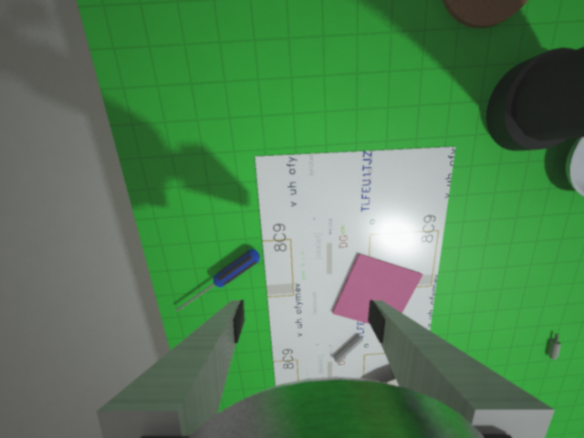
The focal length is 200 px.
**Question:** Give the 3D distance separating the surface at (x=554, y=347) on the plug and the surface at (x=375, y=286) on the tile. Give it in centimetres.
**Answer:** 28.9 cm.

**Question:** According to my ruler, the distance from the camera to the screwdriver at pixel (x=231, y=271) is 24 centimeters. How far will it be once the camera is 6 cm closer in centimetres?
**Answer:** 18 cm.

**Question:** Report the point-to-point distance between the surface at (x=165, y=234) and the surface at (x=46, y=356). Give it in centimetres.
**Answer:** 151.9 cm.

